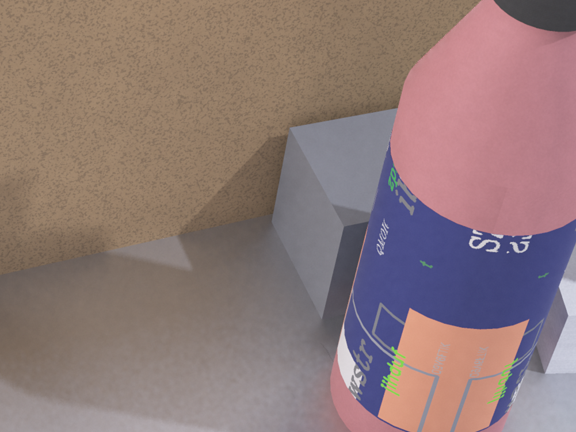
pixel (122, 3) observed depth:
473 mm
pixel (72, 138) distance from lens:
504 mm
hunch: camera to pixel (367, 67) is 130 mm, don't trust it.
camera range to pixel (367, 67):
536 mm
